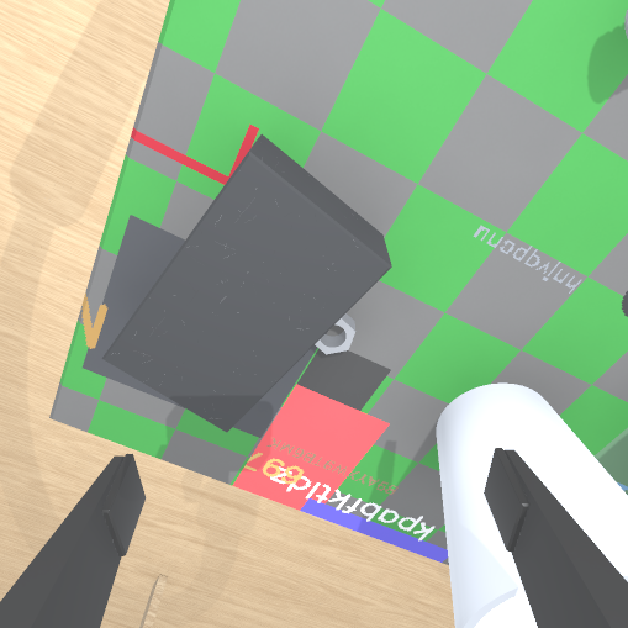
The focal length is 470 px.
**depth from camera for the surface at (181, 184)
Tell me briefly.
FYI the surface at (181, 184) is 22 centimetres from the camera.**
That's 22 centimetres.

